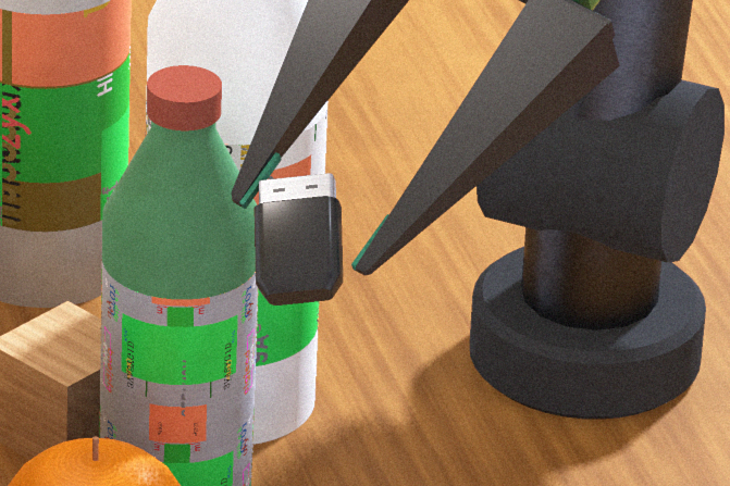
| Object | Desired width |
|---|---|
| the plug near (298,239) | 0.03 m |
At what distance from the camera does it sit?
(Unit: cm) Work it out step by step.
Actual size ≈ 3.1 cm
Edges: (255, 241), (342, 237)
Apparent size = √((342 - 255)² + (241 - 237)²) = 87 px
Focal length ≈ 4800 px
Distance = focal length × actual size / apparent size = 4800 × 3.1 / 87 = 171.0 cm
